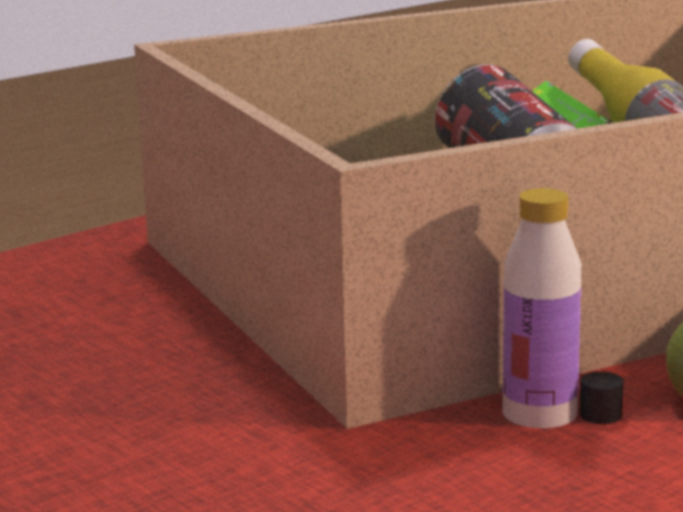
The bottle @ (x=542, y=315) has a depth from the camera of 958 millimeters.
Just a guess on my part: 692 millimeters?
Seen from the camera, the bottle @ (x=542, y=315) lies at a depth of 958 millimeters.
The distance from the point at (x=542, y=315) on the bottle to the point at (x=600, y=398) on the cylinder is 70 millimeters.
